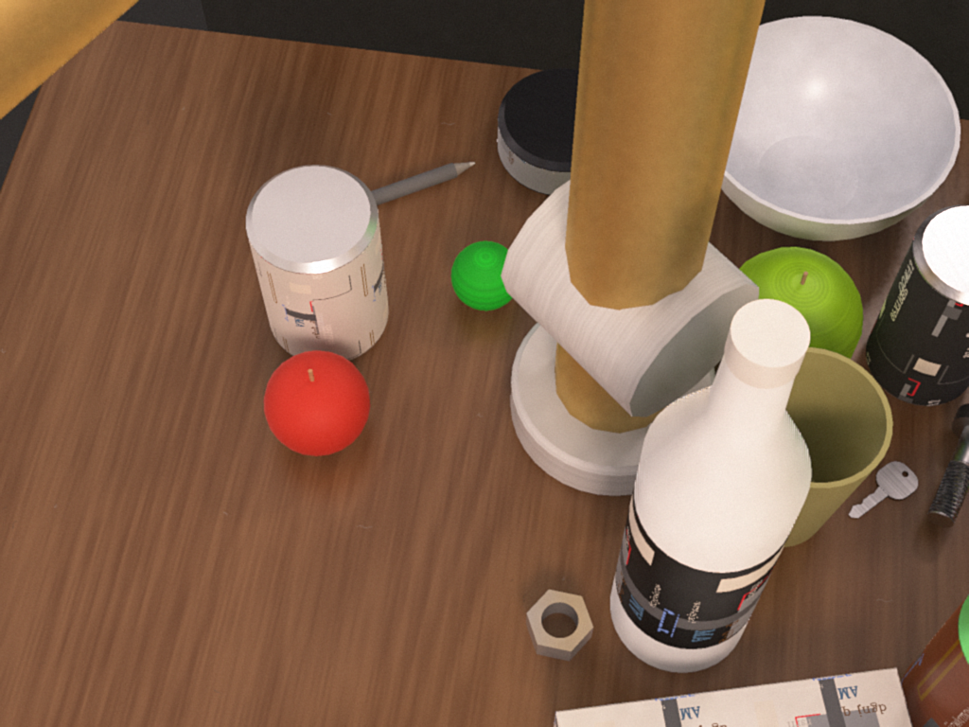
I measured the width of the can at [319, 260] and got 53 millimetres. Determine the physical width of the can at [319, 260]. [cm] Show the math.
Physical size ~ 5.3 cm (your figure)
Answer: 5.3 cm
